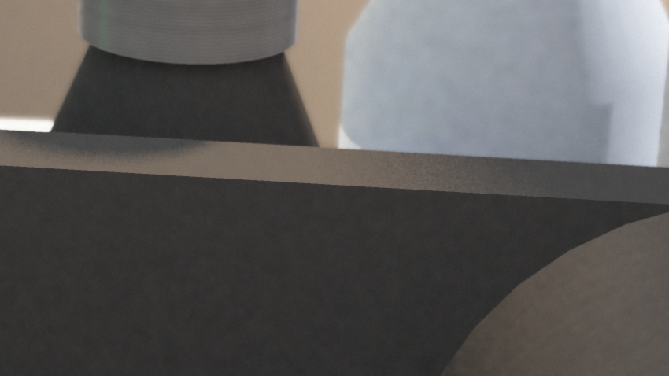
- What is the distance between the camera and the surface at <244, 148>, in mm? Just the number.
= 297
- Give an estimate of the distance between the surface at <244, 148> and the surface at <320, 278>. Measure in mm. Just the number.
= 19
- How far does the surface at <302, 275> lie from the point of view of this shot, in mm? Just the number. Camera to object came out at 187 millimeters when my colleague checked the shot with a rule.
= 187
